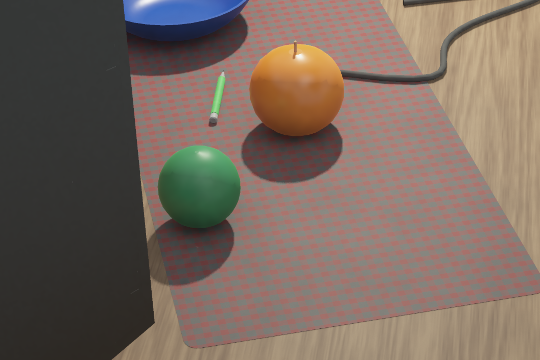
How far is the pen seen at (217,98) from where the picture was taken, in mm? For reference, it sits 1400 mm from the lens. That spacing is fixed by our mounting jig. 1400 mm
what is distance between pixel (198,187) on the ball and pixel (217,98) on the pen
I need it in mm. approximately 210 mm
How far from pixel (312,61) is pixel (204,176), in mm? approximately 171 mm
